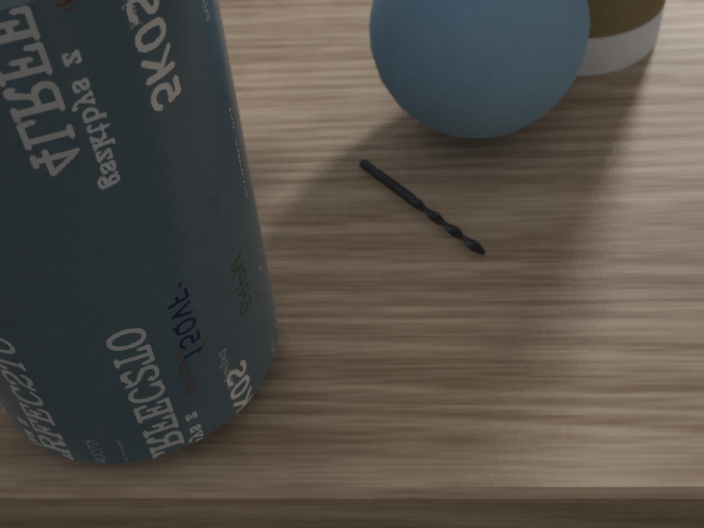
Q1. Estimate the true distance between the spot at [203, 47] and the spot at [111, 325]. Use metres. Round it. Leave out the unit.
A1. 0.06

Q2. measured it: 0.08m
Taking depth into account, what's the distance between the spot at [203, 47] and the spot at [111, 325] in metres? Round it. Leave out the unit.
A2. 0.08

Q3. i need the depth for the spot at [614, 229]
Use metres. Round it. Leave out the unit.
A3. 0.37

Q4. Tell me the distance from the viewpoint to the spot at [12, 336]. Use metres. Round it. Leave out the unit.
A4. 0.25

